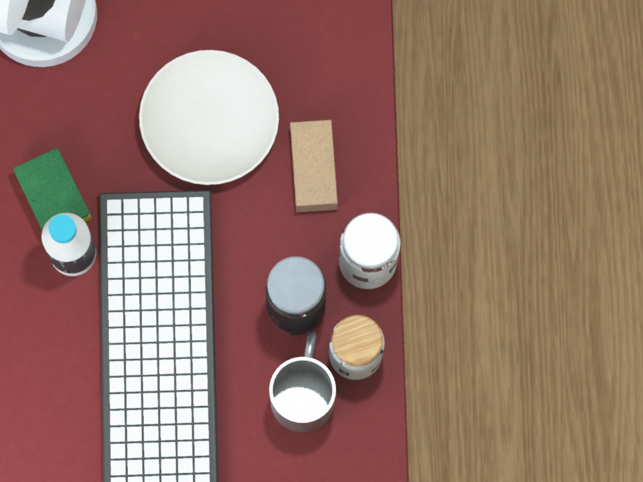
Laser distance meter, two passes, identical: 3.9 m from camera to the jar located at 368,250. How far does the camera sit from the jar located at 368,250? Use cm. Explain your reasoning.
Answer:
Depth ~ 390.0 cm, as given
So the depth is 390.0 cm.
